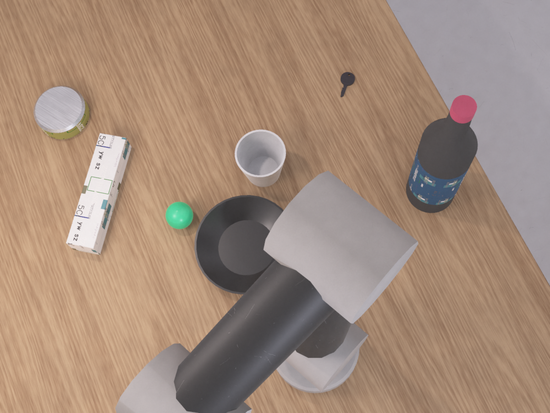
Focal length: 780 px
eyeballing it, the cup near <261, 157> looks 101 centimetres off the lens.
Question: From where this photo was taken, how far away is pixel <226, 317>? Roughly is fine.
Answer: Approx. 77 centimetres.

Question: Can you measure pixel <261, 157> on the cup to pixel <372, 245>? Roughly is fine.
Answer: Approx. 59 centimetres.

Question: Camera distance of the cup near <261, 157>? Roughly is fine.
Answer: Approx. 126 centimetres.

